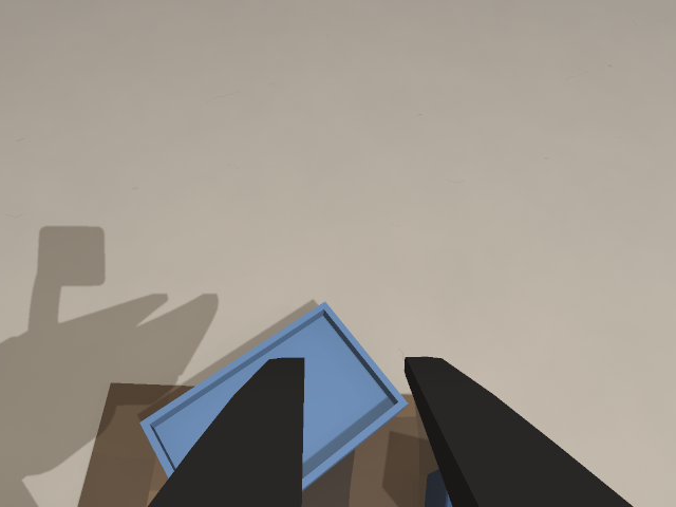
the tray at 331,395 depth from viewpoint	0.27 m
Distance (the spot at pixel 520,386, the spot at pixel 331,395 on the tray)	0.12 m
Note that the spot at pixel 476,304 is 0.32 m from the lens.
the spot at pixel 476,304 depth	0.32 m
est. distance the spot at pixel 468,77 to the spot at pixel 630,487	0.35 m
